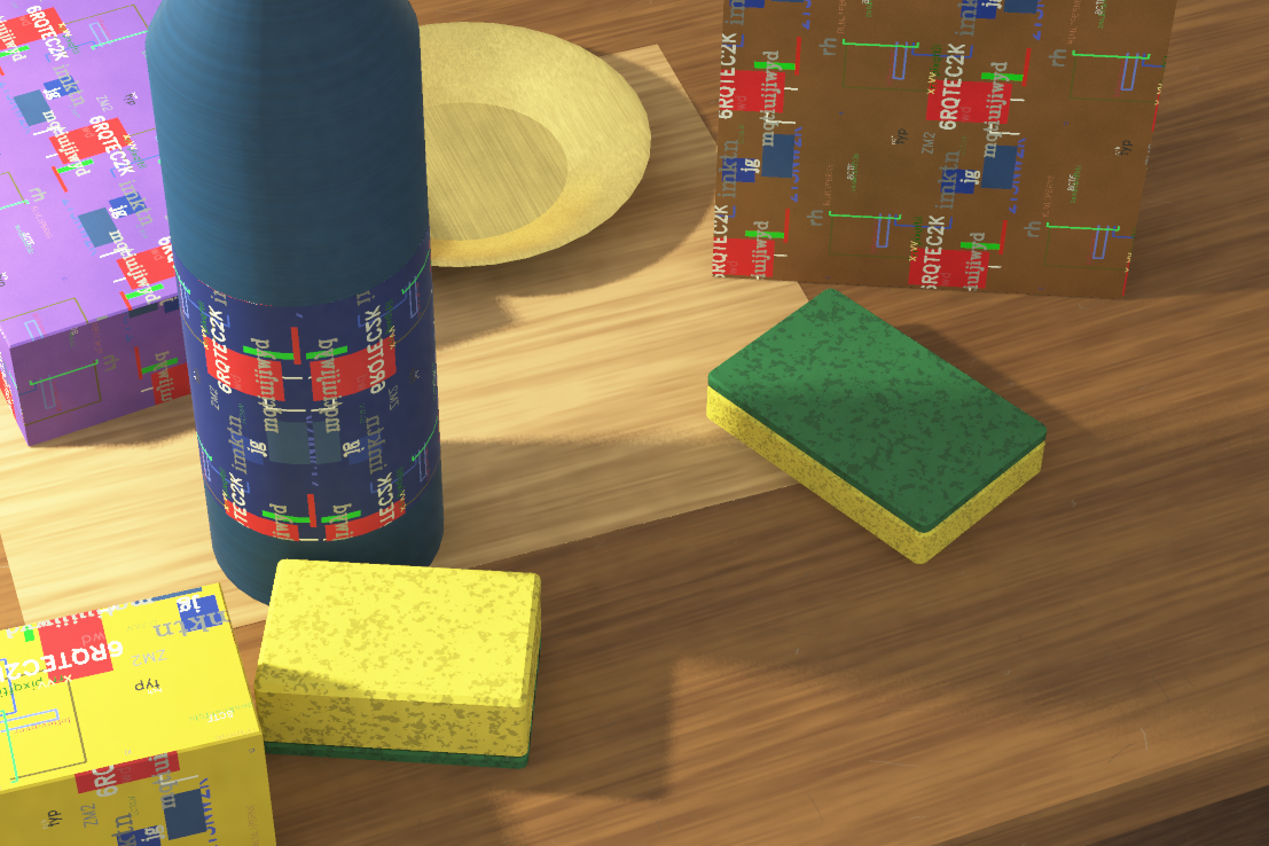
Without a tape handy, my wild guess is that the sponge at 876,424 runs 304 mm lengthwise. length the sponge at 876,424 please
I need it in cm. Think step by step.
Depth ≈ 110.2 cm
Edges: (757, 338), (995, 505)
Apparent size = √((995 - 757)² + (505 - 338)²) = 291 px
Focal length ≈ 2880 px
True size = depth · apparent size / focal length = 110.2 · 291 / 2880 = 11.1 cm
